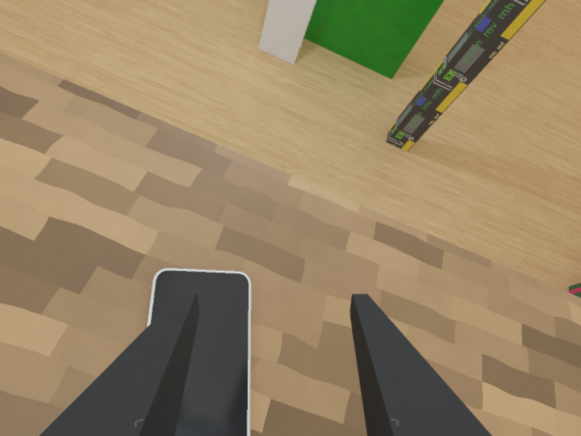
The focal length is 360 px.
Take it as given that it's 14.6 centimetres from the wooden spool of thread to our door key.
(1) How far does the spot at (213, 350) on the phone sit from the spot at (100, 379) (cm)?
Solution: 14.6 cm
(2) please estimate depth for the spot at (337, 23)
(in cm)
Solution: 177.5 cm
